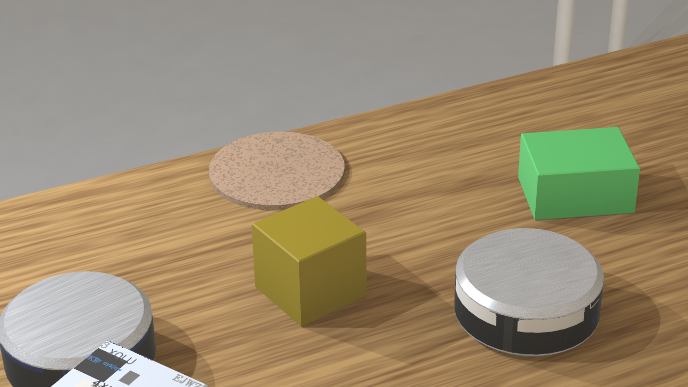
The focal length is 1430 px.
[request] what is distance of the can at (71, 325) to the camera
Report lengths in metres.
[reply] Approximately 0.784 m
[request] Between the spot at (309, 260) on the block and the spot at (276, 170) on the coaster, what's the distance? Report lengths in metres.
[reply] Approximately 0.167 m
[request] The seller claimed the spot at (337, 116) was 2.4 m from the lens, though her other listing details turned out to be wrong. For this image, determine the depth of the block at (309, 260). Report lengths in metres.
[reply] Approximately 0.813 m
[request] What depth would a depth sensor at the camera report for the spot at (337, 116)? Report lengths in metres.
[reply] Approximately 2.575 m
